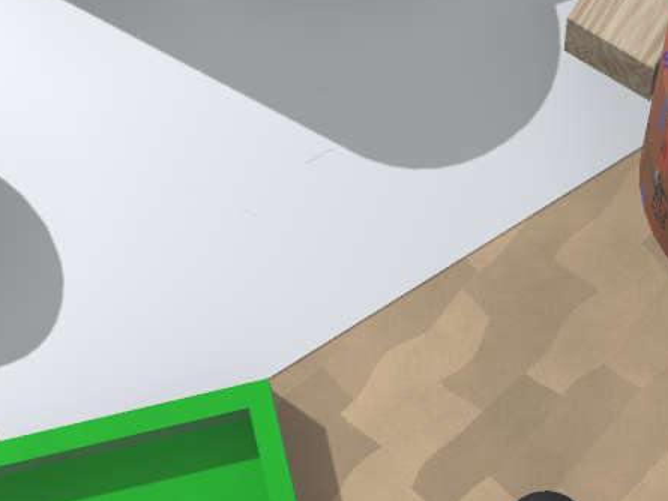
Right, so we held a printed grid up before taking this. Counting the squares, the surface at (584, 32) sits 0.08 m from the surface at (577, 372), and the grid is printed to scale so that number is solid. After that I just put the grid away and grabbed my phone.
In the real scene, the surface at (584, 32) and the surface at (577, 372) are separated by 0.08 m, point to point.
